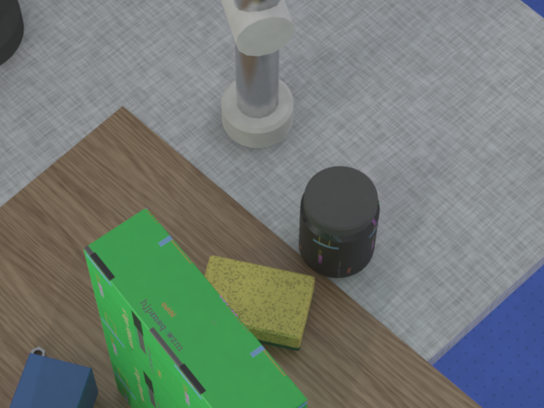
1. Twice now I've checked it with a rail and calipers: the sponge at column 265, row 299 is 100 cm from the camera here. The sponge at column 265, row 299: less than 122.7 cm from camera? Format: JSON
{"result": true}
